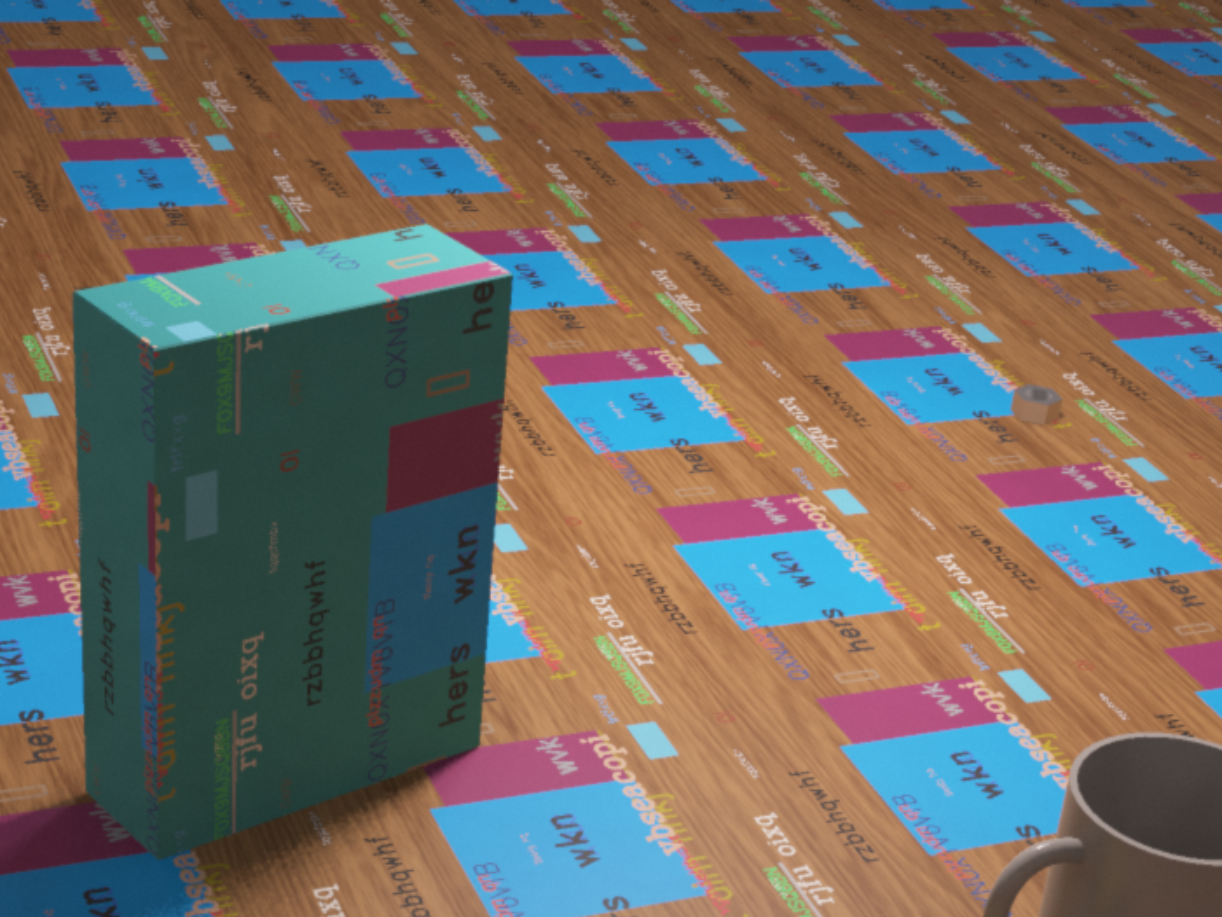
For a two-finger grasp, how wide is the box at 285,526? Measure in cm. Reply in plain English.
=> It's about 17.2cm across.
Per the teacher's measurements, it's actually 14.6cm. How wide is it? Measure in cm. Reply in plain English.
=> 14.6cm
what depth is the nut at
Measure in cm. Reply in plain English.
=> The camera is 124.3cm from the nut.
